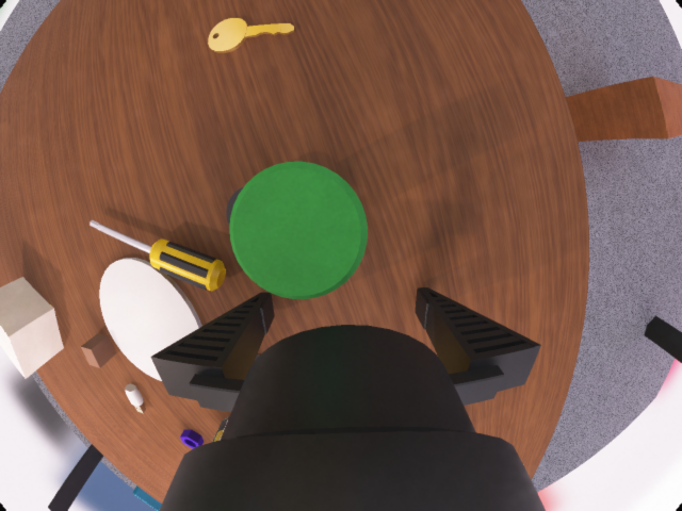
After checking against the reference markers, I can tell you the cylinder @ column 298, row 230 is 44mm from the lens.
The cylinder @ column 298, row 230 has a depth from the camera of 44mm.
